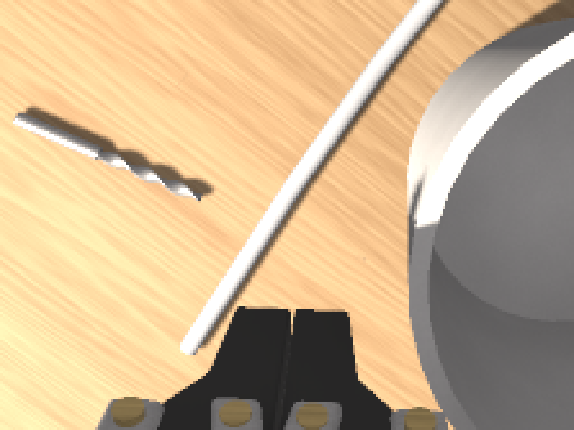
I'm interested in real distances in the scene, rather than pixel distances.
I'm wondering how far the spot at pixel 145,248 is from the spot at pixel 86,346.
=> 36 mm
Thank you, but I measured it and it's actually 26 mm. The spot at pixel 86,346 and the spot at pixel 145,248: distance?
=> 26 mm
